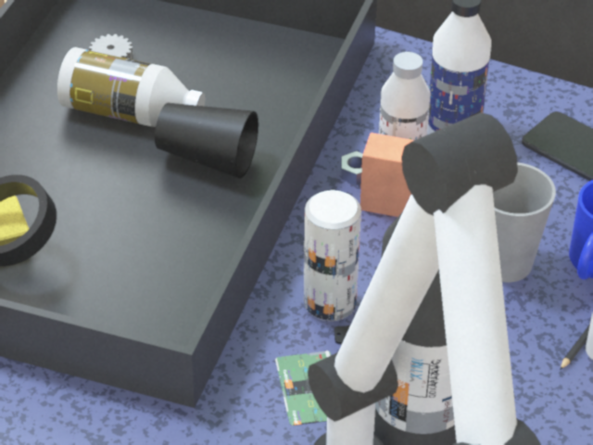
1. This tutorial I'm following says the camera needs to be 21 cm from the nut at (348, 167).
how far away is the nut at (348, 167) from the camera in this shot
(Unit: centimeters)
Approximately 174 cm.
